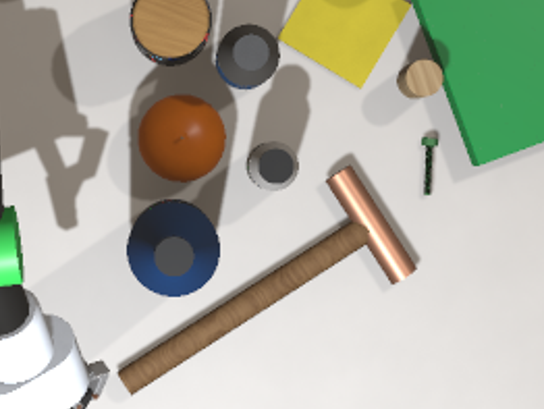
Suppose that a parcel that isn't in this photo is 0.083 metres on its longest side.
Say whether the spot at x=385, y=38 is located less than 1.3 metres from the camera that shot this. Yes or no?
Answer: no
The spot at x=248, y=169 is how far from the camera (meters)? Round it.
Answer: Depth: 1.8 metres.
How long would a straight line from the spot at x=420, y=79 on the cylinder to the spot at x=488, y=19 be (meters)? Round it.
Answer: Approximately 0.1 metres.
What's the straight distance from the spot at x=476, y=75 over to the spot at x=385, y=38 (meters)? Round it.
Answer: Looks like 0.1 metres.
